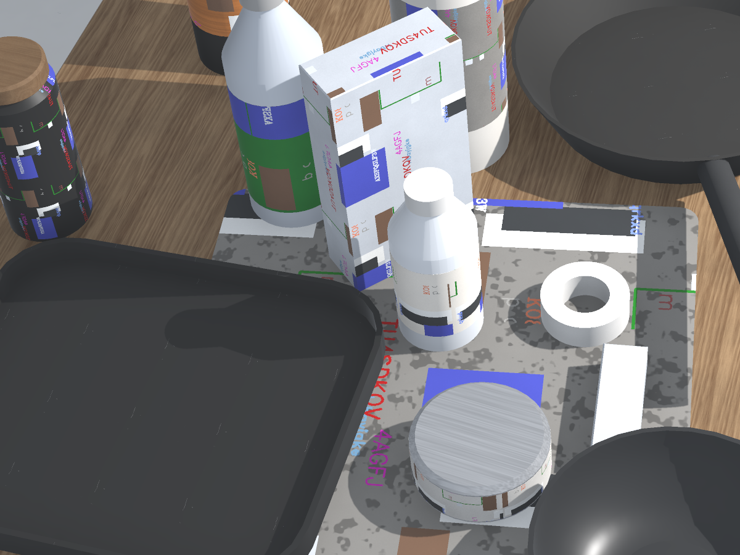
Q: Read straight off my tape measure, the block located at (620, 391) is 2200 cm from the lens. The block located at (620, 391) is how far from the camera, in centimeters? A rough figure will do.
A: That 2200 cm doesn't fit this picture. I'd estimate 108 cm.
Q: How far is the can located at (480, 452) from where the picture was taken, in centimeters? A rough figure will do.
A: I'd estimate 104 cm.
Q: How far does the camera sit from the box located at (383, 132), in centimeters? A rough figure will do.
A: Close to 110 cm.
